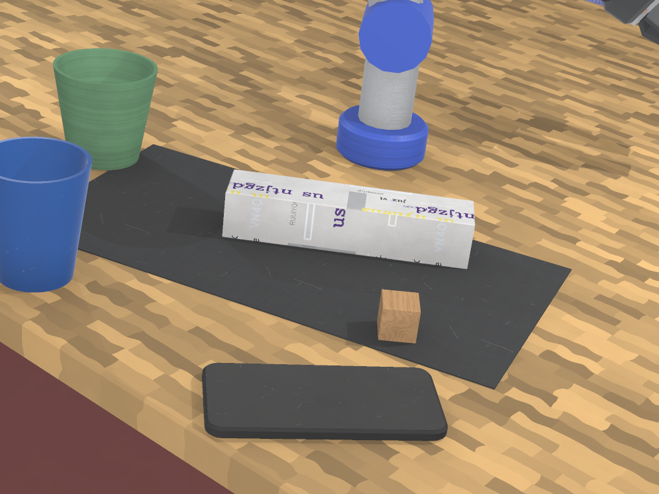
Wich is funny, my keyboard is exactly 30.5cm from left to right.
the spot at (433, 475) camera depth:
76.3cm
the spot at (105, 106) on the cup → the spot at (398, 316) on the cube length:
33.6cm
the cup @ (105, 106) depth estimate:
105.3cm
